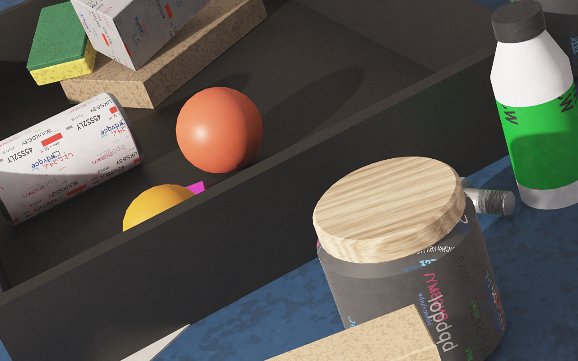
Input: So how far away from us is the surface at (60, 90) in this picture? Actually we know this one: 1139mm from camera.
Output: 1139mm
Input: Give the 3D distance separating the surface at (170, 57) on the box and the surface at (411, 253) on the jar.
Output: around 538mm
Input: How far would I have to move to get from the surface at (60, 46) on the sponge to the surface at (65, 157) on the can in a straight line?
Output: around 223mm
